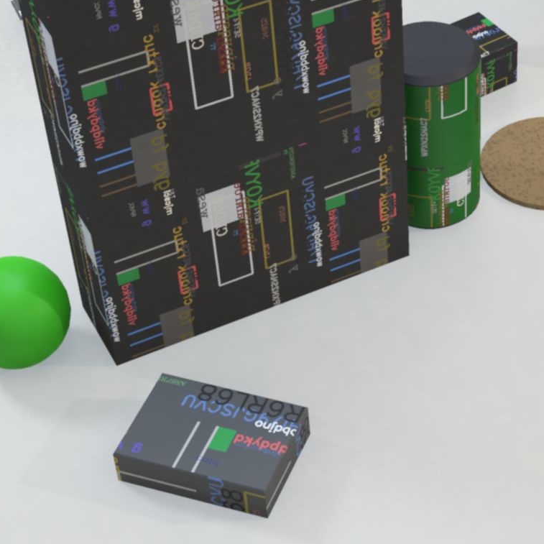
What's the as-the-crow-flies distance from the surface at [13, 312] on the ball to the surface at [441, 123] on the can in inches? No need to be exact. A string stretched from the surface at [13, 312] on the ball to the surface at [441, 123] on the can would measure 11 in.
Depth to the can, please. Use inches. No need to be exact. The distance from the camera to the can is 41 in.
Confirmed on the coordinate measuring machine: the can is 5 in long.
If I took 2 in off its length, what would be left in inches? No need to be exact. It works out to 3 in.
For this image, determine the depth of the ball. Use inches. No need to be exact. The distance from the camera to the ball is 37 in.
